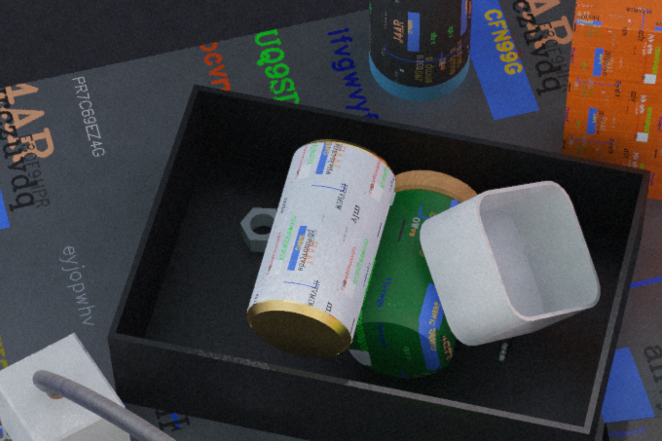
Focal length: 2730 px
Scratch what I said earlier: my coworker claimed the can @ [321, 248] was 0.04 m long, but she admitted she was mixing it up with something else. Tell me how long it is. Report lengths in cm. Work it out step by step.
Distance from the camera ~ 167.6 cm
Edges: (292, 352), (351, 143)
Apparent size = sqrt((351 - 292)**2 + (352 - 143)**2) = 217 px
Real size = distance from the camera * apparent size / focal length = 167.6 * 217 / 2730 = 13.3 cm
